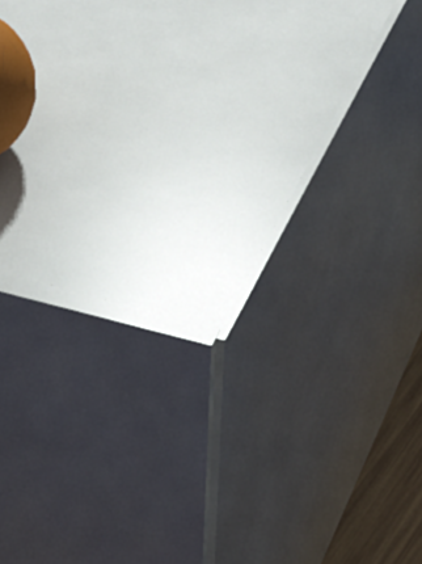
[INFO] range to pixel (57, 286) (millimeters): 897
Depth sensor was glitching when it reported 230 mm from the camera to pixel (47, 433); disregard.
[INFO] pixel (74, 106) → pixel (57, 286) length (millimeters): 120
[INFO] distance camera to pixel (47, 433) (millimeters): 931
